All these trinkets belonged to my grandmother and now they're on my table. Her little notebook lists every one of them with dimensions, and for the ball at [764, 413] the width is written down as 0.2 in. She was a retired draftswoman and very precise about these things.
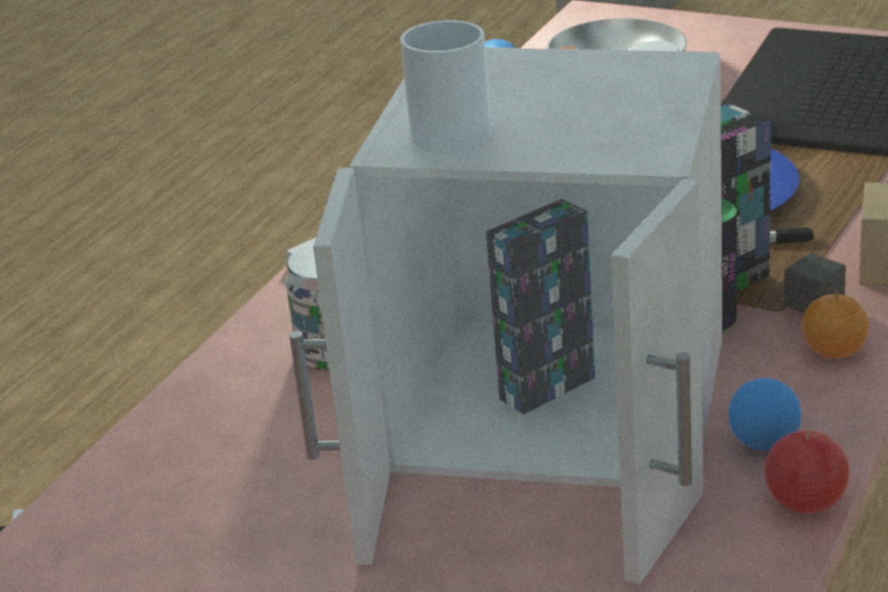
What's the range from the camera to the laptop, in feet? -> About 7.6 feet.
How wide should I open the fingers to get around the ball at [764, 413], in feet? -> I think there's been a mix-up: it looks like 0.2 feet, not 0.2 in.
